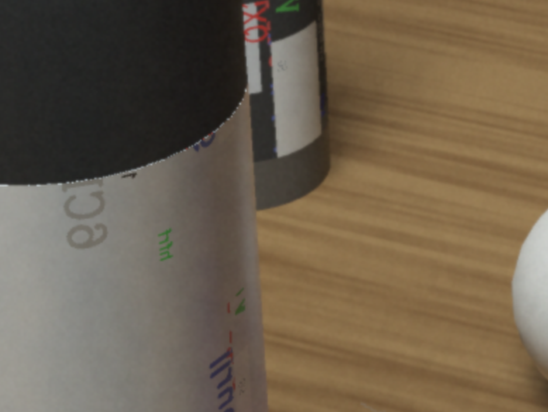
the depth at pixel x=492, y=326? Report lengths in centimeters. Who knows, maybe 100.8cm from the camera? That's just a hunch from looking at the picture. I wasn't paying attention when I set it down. 83.9
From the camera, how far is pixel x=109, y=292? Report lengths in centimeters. 62.4
